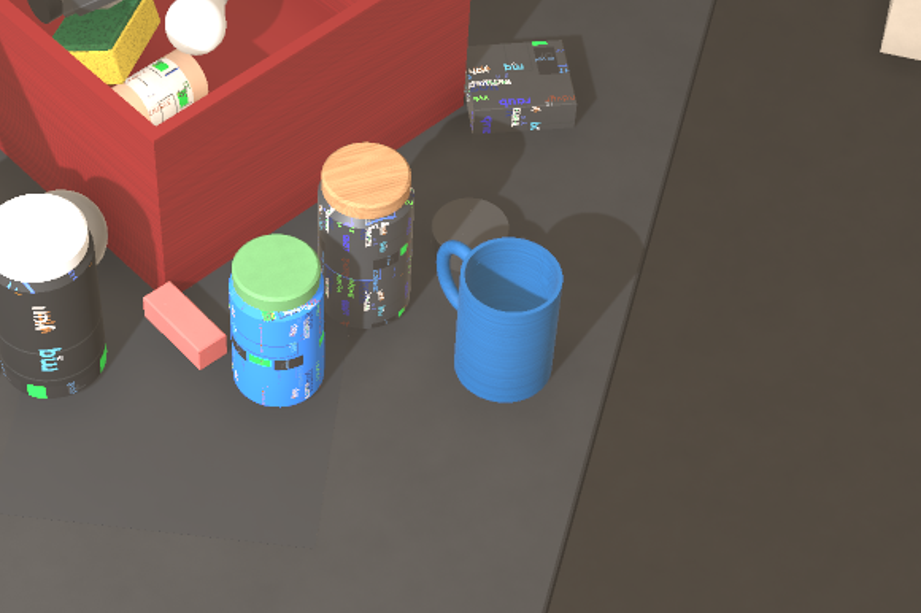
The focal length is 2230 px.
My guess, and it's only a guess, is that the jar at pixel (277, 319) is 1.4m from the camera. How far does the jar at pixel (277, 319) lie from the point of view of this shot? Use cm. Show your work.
True span ~ 6.2 cm
Edge pixels: (231, 319), (323, 319)
Apparent span = 323 - 231 = 92 px
Distance from the camera = focal length * true span / apparent span = 2230 * 6.2 / 92 = 150.3 cm
